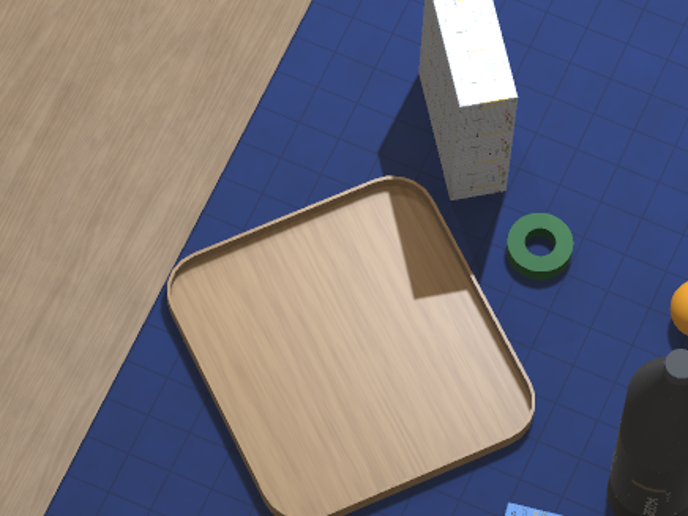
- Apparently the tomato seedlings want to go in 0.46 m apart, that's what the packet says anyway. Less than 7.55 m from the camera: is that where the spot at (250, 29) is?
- Yes.
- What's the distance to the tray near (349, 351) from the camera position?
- Approximately 4.04 m.
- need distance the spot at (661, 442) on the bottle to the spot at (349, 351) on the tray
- Approximately 0.41 m.
